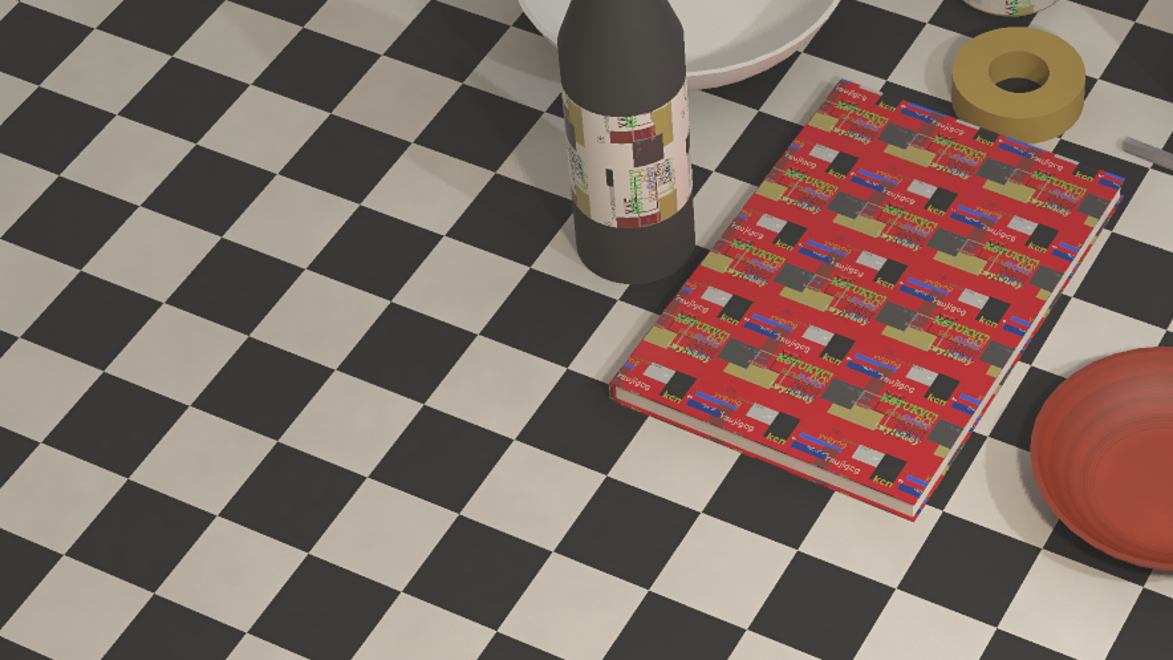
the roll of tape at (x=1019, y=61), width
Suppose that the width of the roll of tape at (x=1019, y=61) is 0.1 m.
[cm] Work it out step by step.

Real span ≈ 10.0 cm (from the question)
No estimate is needed, so the answer is 10.0 cm.
